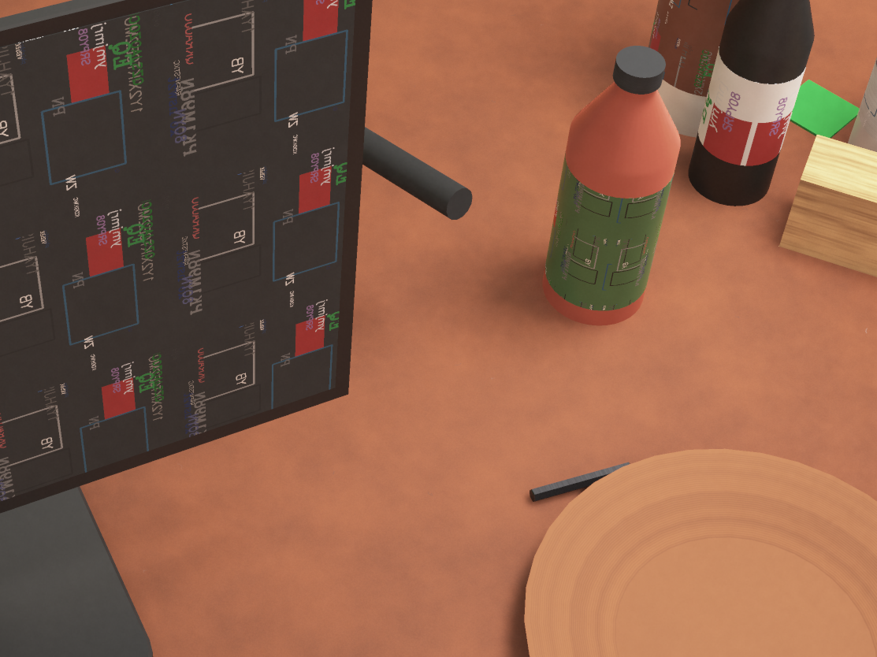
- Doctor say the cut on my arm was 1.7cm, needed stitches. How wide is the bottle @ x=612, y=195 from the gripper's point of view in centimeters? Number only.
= 6.8
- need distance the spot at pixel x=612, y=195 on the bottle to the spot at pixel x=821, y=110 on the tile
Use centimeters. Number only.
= 32.4
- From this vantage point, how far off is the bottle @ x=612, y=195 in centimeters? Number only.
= 108.3
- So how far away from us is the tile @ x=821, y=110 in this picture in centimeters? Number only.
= 132.9
